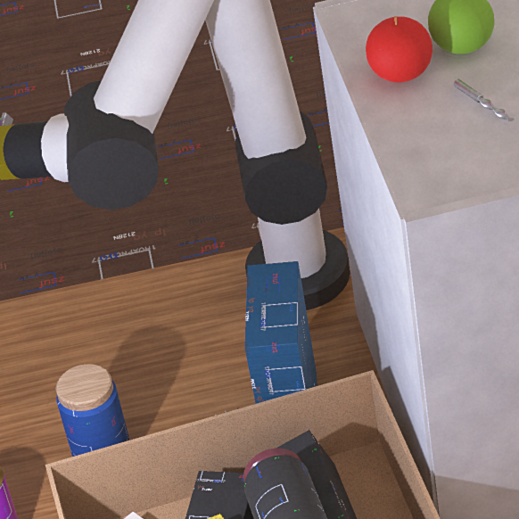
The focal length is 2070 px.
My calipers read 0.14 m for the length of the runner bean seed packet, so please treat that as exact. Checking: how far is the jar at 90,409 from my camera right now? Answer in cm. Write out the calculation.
Actual size ≈ 10.3 cm
Endpoints: (78, 365), (101, 448)
Size in pixels = √((101 − 78)² + (448 − 365)²) = 86 px
Depth = focal length × actual size ÷ size in pixels = 2070 × 10.3 ÷ 86 = 247.9 cm
